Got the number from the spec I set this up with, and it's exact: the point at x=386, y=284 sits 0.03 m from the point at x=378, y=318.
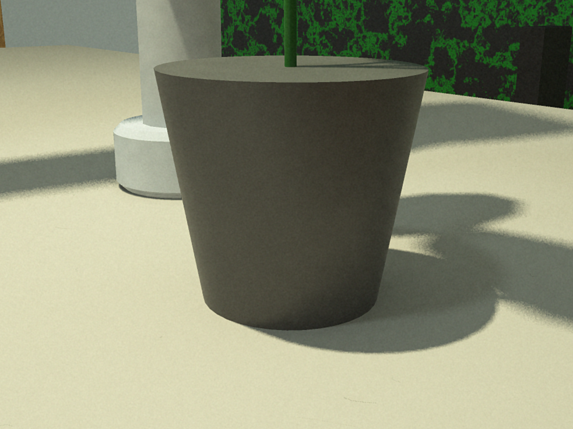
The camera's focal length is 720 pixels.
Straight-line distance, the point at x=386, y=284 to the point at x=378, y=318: 0.03 m.
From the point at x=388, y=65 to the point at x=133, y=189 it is 0.185 m.
